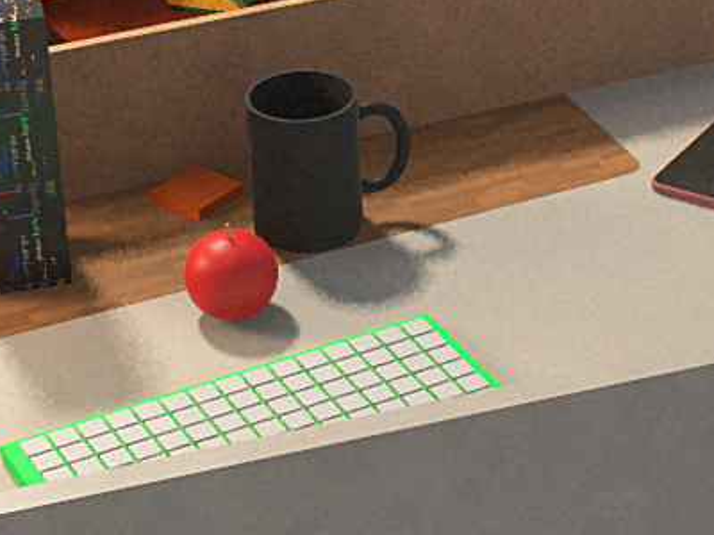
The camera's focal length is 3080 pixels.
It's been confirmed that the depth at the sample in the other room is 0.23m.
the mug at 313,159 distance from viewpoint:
2.1m
